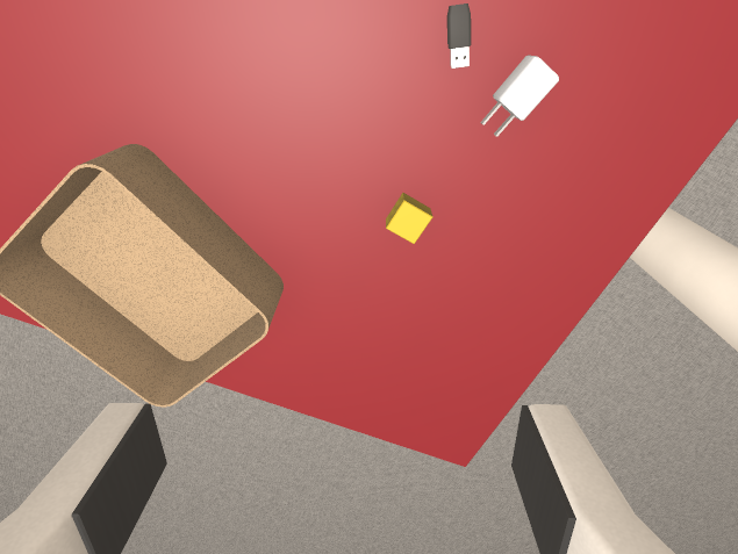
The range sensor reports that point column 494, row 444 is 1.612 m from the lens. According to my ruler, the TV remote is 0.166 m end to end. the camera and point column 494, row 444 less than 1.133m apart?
no

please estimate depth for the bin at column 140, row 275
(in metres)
0.469m

